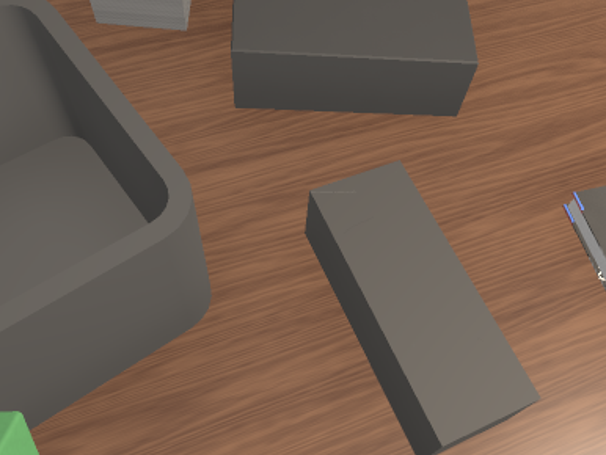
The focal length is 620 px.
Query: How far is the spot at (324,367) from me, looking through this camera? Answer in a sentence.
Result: The depth is 27 centimeters.
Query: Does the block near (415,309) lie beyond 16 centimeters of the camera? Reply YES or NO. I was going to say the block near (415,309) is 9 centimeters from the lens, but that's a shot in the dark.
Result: YES
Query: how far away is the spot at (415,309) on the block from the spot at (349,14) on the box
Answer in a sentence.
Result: I get 16 centimeters.
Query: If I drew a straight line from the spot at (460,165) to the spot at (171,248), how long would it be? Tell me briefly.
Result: Straight line: 18 centimeters.
